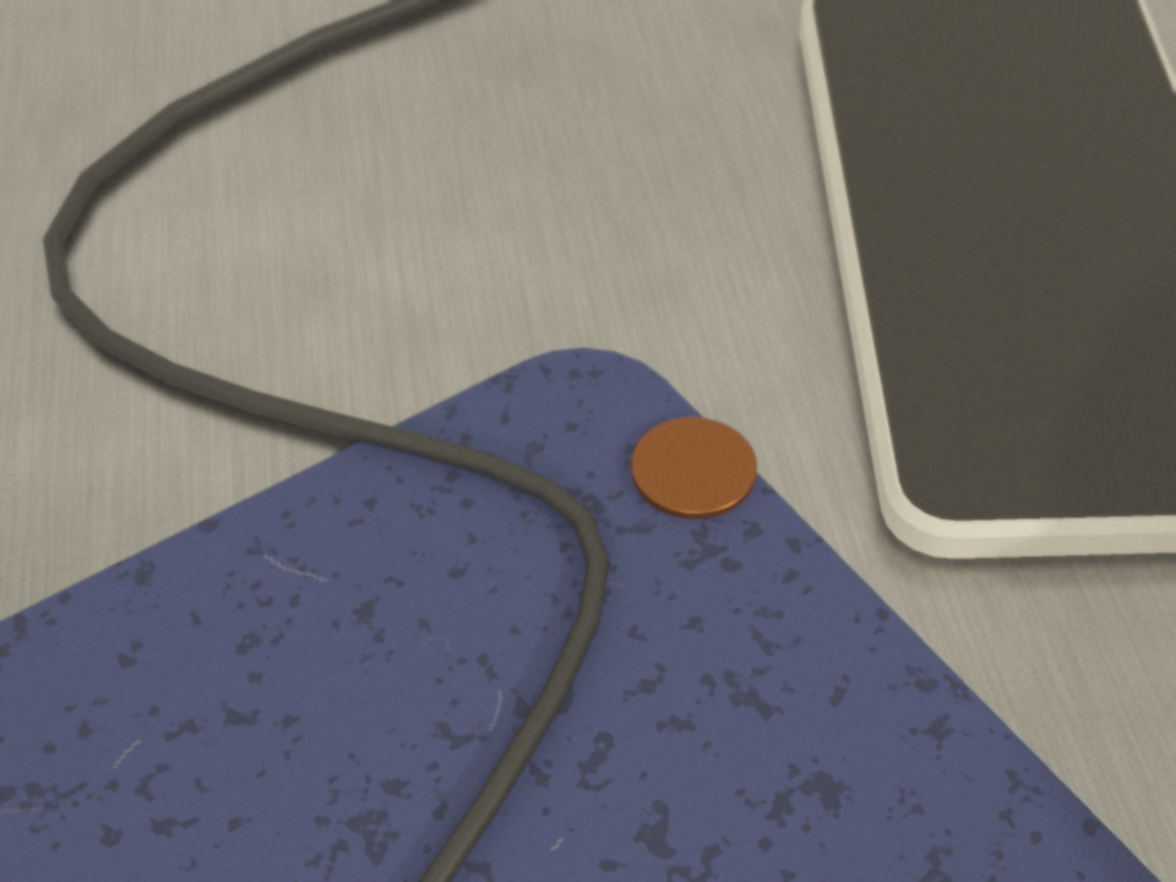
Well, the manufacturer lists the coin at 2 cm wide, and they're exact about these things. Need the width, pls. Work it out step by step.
Real span = 2.0 cm (your figure)
Answer: 2.0 cm
